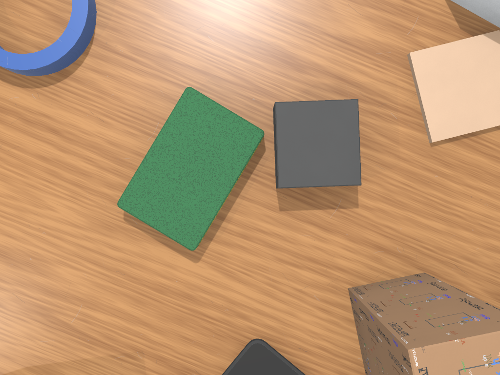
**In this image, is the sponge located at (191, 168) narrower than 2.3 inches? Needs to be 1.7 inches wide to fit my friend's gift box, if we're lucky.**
No.

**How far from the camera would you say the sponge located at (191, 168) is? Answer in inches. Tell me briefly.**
Close to 17.1 inches.

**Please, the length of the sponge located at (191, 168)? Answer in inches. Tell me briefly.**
Looks like 4.2 inches.

